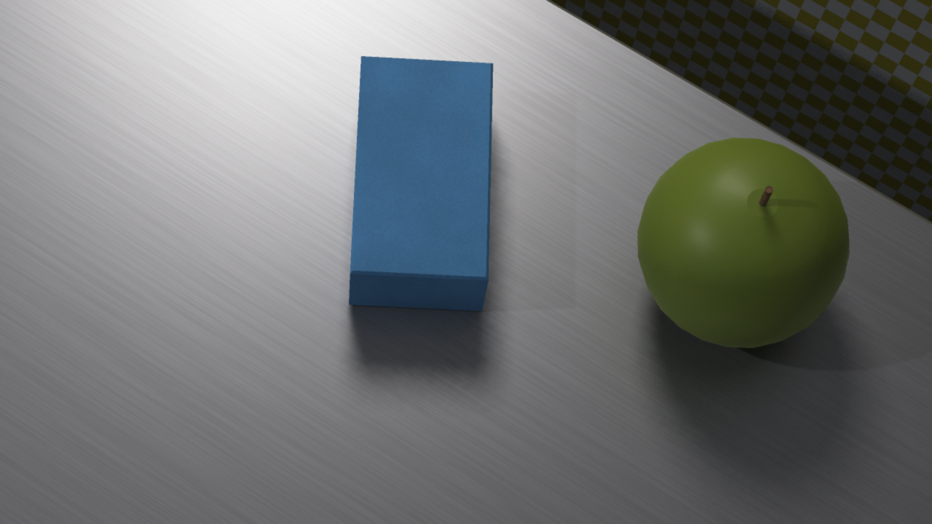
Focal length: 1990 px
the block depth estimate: 661 mm
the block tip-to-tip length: 85 mm
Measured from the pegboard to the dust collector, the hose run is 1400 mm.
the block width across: 45 mm
